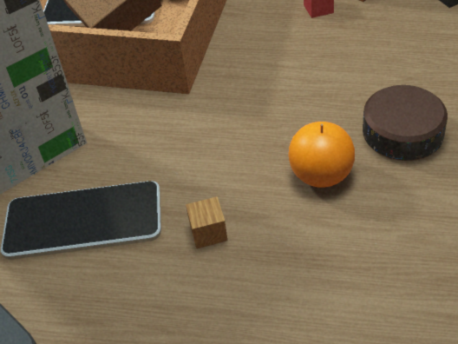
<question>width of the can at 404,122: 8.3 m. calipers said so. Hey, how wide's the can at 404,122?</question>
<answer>That 8.3 m doesn't fit this picture. I'd estimate 8.3 cm.</answer>
